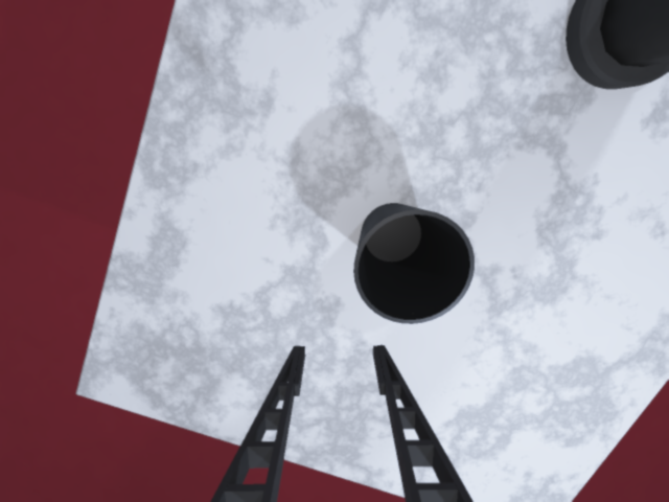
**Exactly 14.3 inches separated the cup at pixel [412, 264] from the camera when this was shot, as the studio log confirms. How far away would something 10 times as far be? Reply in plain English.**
Going by the figure you gave, it's 143 inches.

